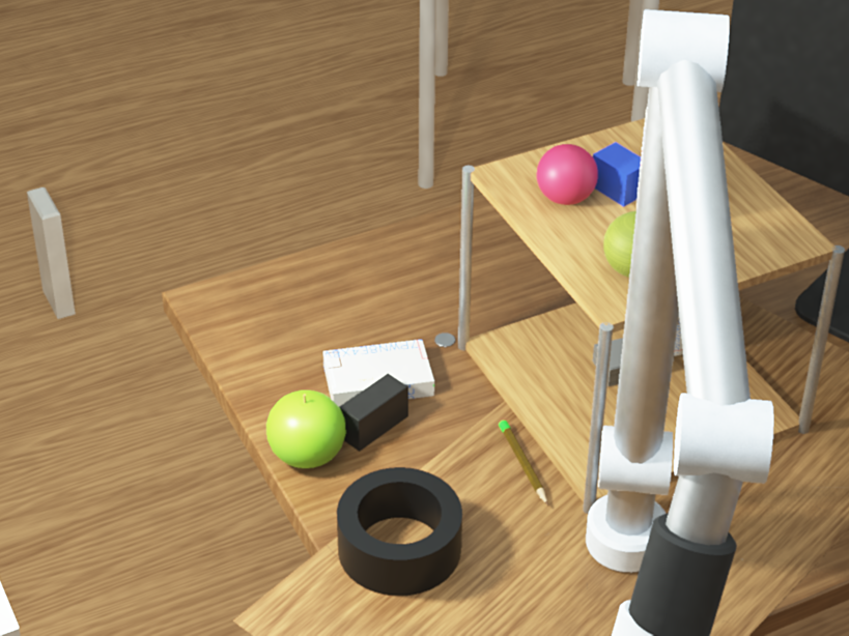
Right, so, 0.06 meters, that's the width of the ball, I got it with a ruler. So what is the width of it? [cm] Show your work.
True span = 6.0 cm (as stated)
Answer: 6.0 cm
